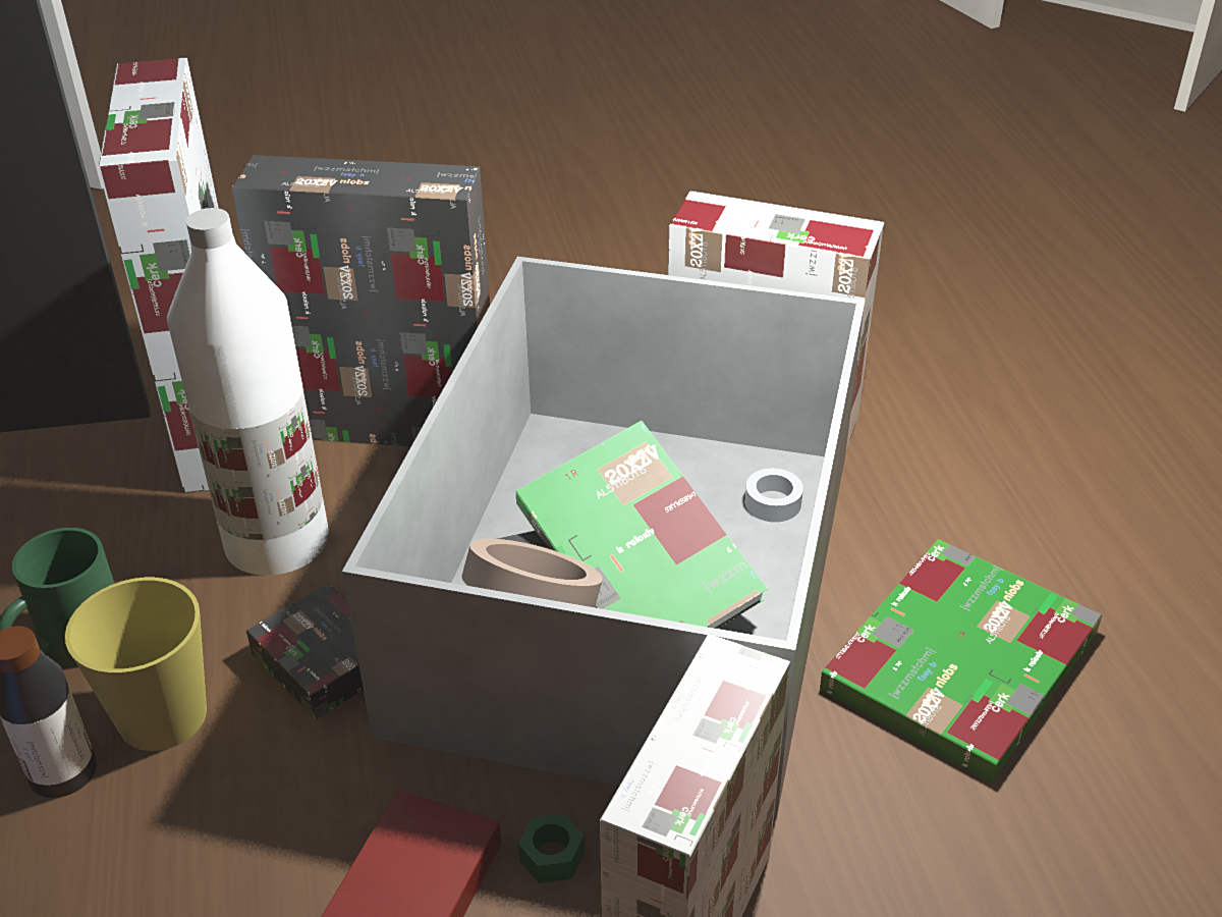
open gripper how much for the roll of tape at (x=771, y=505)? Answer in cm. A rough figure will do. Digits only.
5
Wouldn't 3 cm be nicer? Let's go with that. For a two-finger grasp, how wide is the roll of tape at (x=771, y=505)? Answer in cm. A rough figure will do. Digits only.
5
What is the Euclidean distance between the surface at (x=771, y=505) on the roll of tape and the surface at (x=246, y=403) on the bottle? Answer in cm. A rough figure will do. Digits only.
44
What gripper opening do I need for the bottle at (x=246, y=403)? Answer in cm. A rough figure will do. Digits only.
9
